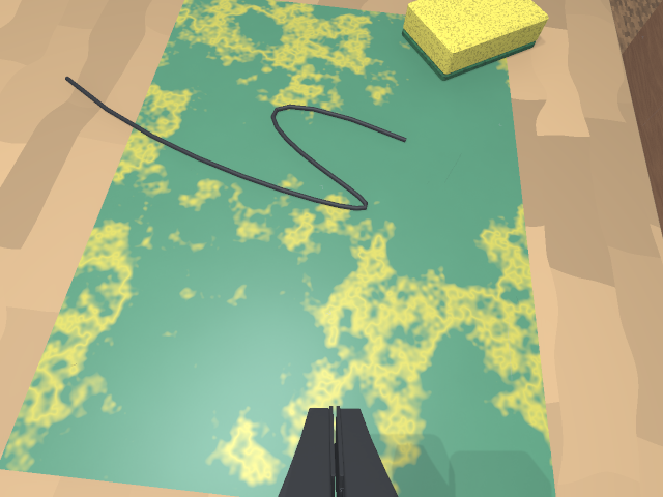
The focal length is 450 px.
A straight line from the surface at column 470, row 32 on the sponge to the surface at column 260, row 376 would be 30.2 cm long.
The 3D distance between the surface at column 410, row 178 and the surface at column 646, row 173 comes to 18.1 cm.
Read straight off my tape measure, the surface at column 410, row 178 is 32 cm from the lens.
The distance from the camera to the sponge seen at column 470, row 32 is 35 cm.
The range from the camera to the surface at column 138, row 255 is 28.2 cm.
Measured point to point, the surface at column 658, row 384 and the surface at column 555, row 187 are 14.2 cm apart.
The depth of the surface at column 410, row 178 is 32 cm.
